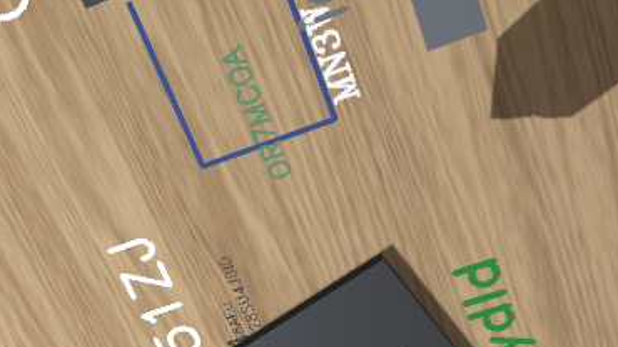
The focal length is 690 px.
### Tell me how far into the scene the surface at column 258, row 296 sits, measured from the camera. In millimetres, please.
~218 millimetres

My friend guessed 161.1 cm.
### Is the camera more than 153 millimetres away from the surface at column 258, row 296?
yes

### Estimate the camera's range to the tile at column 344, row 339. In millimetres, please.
~219 millimetres

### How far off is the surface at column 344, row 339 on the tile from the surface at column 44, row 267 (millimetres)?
~96 millimetres

